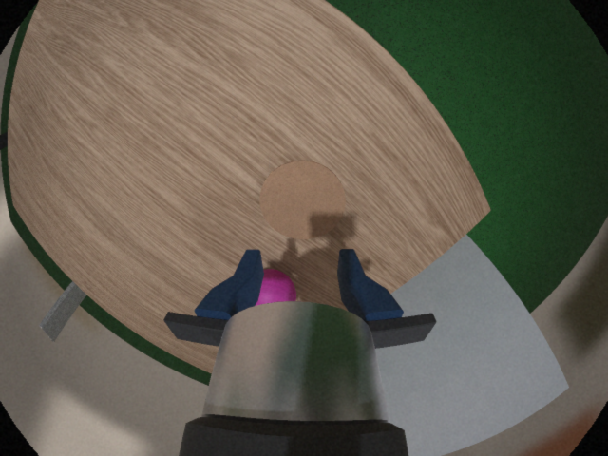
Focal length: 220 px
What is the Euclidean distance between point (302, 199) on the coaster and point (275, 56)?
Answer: Approx. 149mm.
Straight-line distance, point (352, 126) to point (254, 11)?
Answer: Approx. 155mm.
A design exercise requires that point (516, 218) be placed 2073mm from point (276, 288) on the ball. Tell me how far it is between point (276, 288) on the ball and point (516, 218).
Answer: Approx. 2110mm.
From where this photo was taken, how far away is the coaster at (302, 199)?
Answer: Approx. 227mm.
